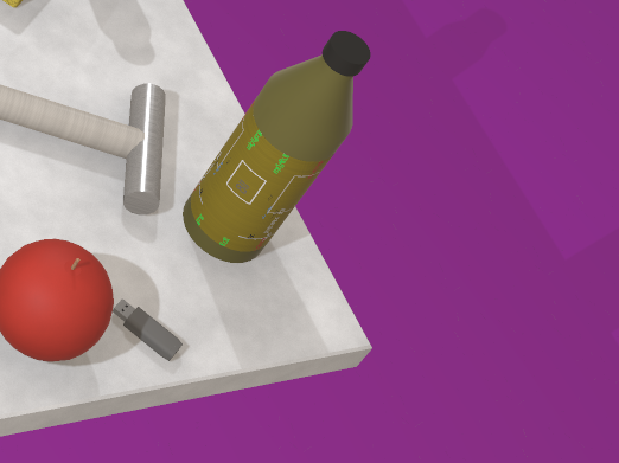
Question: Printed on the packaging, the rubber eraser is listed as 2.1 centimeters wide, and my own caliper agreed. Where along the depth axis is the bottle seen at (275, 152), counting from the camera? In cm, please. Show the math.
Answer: True span ≈ 6.5 cm
Opposite edges: (243, 117), (321, 170)
Span in pixels = √((321 − 243)² + (170 − 117)²) = 94 px
Focal length ≈ 1890 px
Depth = focal length × true span ÷ span in pixels = 1890 × 6.5 ÷ 94 = 130.7 cm
